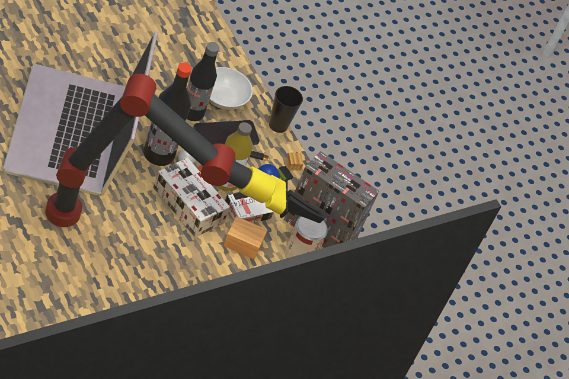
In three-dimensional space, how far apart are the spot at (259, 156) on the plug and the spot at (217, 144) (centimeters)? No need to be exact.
52 centimetres
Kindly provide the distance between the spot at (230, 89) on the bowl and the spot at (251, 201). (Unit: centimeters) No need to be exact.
37 centimetres
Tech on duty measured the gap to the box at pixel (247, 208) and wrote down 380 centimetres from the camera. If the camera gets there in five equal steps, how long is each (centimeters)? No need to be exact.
76 centimetres
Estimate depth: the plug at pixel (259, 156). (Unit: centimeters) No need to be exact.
394 centimetres
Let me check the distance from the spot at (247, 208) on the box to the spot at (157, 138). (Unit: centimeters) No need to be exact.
26 centimetres
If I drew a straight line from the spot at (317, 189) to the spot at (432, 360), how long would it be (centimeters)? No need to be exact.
98 centimetres
